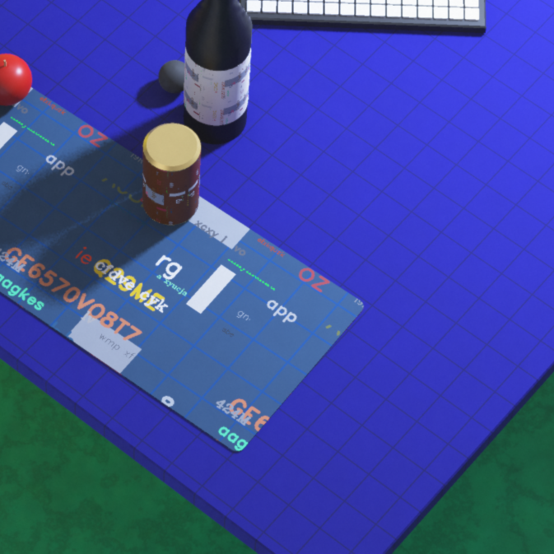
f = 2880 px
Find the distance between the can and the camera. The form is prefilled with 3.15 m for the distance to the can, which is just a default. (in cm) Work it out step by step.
Real size ≈ 6.5 cm
Edges: (142, 174), (199, 174)
Size in the image = 199 - 142 = 57 px
Distance = focal length · real size / size in the image = 2880 · 6.5 / 57 = 328.4 cm
